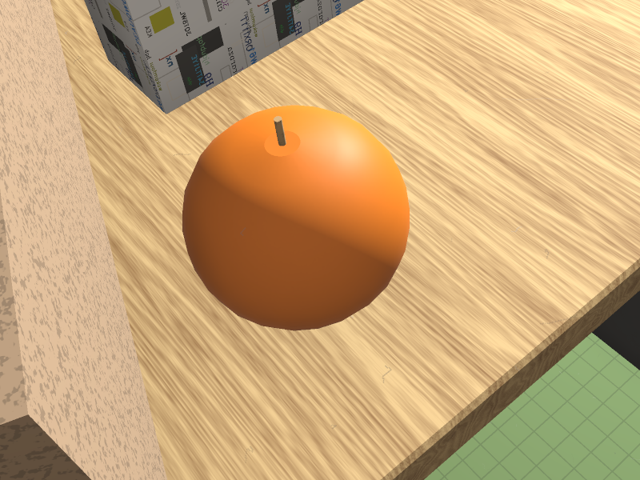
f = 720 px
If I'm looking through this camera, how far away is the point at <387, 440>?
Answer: 239mm from the camera.
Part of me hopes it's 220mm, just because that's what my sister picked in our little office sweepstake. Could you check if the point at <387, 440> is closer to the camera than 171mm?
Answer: No.
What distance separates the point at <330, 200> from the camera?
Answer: Roughly 217mm.
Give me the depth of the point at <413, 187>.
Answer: The camera is 306mm from the point at <413, 187>.
